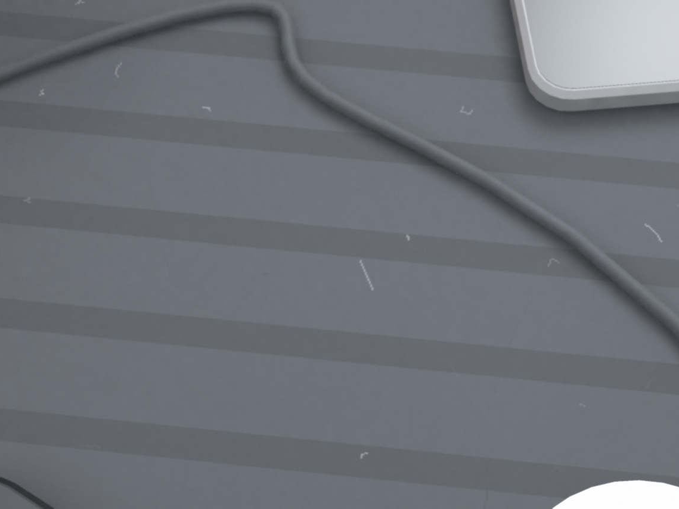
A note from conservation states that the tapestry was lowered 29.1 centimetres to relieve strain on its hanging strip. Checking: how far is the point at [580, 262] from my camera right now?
Approx. 34.7 centimetres

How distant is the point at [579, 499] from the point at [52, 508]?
Approx. 11 centimetres

